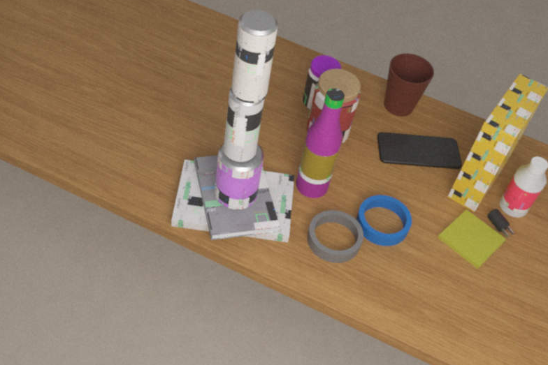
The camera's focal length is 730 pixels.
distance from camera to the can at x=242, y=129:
110.5 centimetres
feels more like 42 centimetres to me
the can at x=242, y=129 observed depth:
110.5 centimetres
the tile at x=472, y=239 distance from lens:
129.8 centimetres
